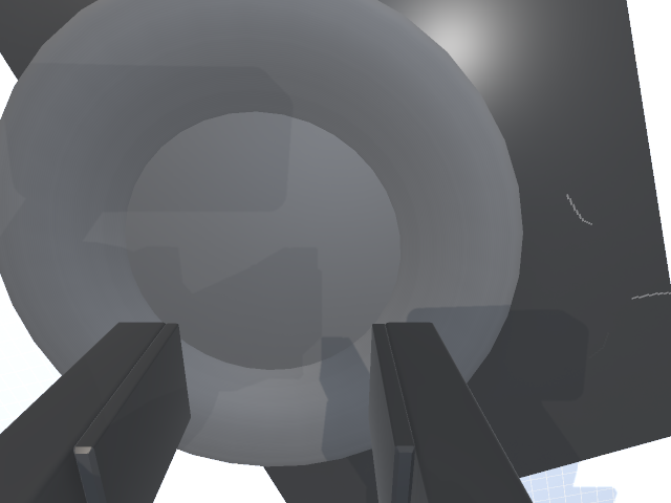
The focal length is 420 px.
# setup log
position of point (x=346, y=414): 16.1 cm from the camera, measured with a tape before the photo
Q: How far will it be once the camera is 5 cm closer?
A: That would be 11.1 cm.
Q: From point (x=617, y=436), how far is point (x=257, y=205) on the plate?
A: Straight line: 17.6 cm.
